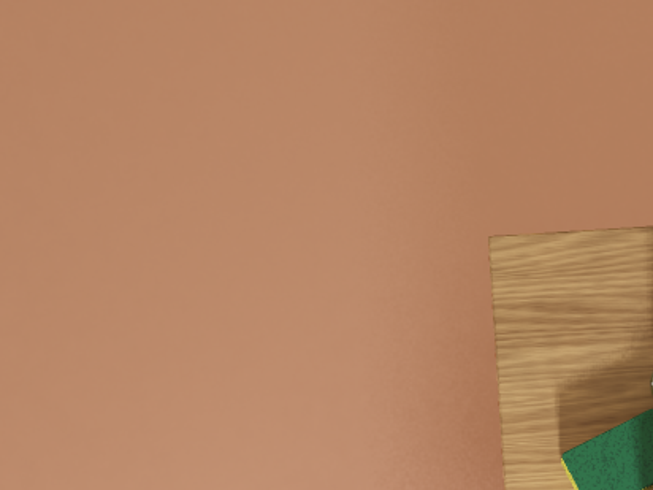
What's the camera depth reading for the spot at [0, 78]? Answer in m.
3.23
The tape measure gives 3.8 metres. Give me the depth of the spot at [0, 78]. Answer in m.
3.8
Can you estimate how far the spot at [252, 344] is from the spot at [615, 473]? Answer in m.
1.21
